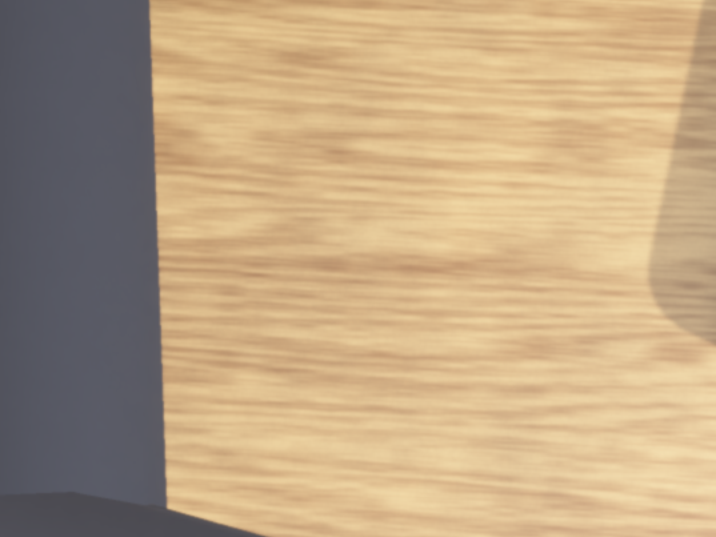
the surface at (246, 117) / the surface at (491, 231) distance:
7.6 cm.
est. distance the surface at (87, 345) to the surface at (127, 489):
2.1 cm.
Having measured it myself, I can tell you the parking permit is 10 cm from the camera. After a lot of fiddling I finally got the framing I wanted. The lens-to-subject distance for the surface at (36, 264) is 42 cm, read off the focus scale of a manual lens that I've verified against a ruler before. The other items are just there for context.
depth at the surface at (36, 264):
42 cm.
